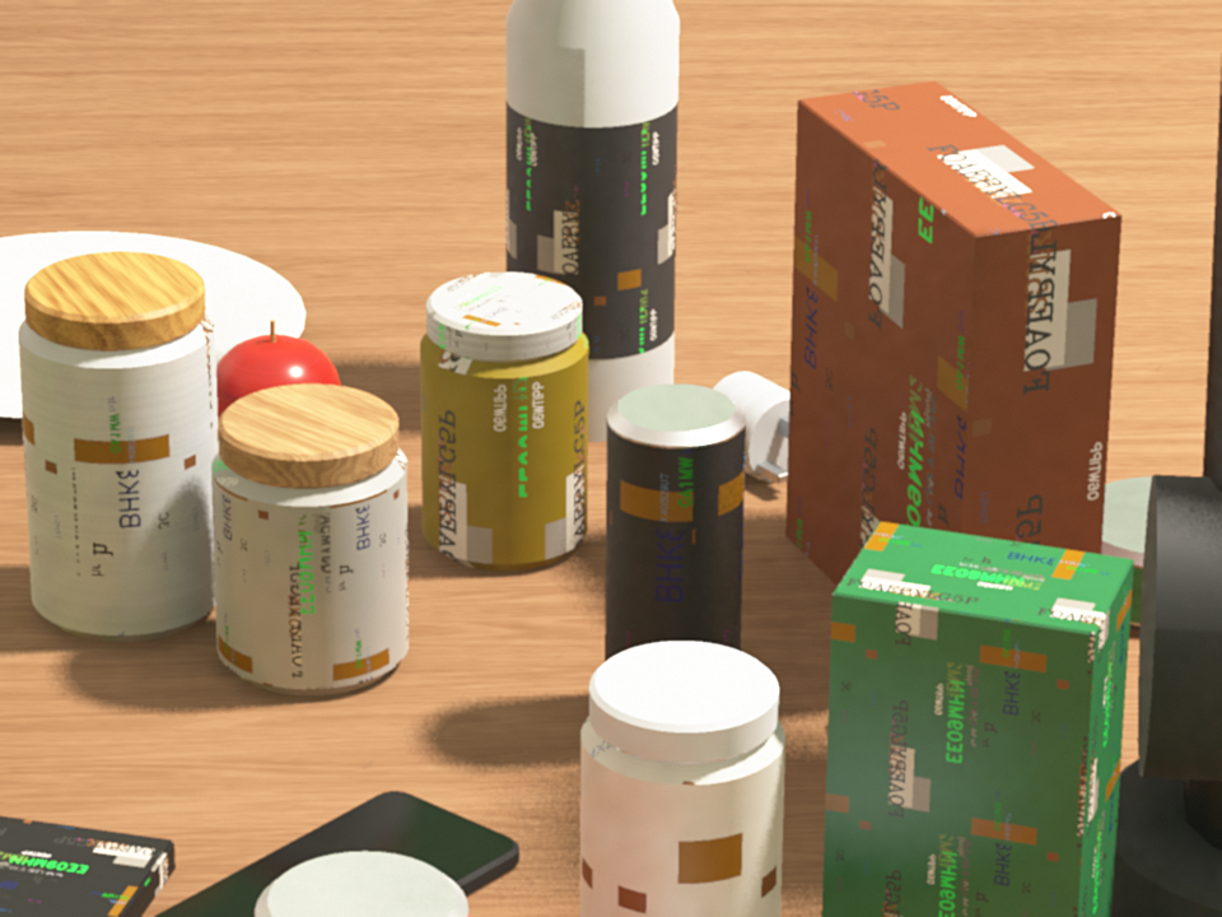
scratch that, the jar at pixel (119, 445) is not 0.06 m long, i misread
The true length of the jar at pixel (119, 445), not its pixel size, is 0.16 m.
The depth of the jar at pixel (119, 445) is 1.73 m.
